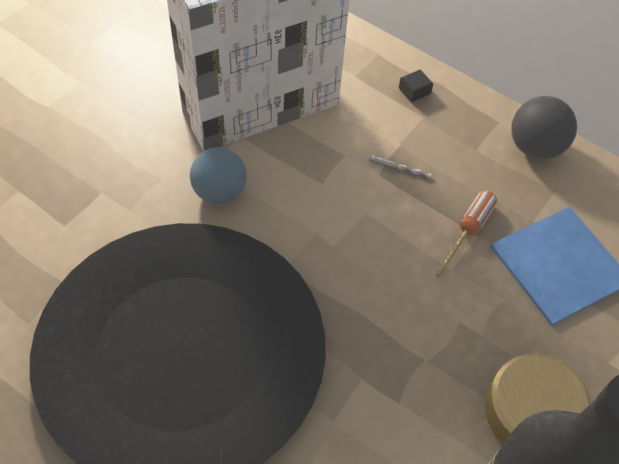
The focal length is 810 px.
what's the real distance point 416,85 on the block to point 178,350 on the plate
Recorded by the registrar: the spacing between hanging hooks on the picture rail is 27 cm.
Approx. 40 cm
